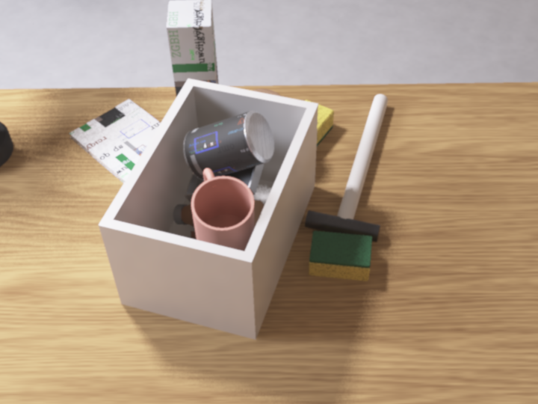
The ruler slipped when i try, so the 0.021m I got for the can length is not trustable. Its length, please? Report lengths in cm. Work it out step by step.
Distance ≈ 104.2 cm
Endpoints: (186, 160), (271, 132)
Span in pixels = √((271 - 186)² + (160 - 132)²) = 89 px
Focal length ≈ 750 px
True span = distance × span in pixels / focal length = 104.2 × 89 / 750 = 12.4 cm
